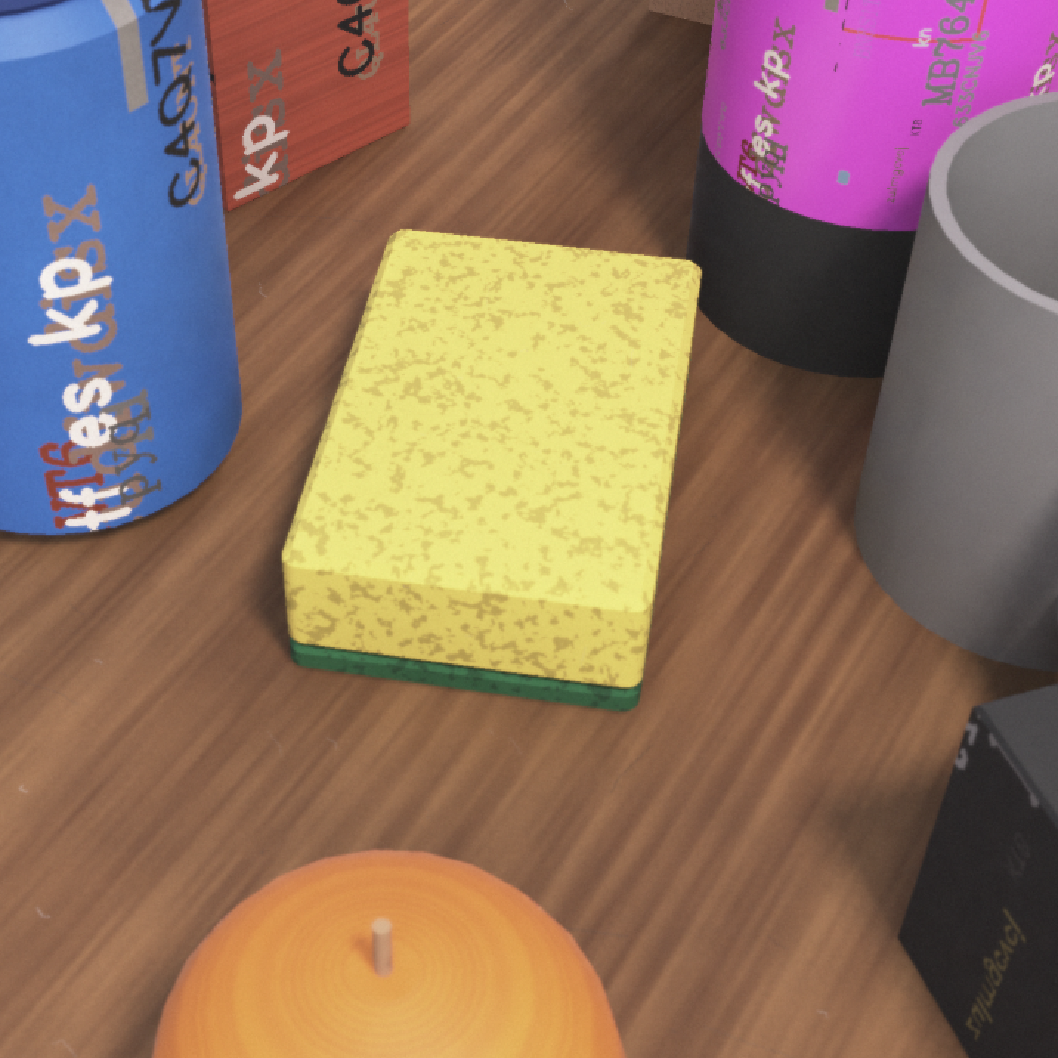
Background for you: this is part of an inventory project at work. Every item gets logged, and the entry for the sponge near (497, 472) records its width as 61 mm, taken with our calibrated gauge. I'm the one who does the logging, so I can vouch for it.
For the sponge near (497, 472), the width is 61 mm.
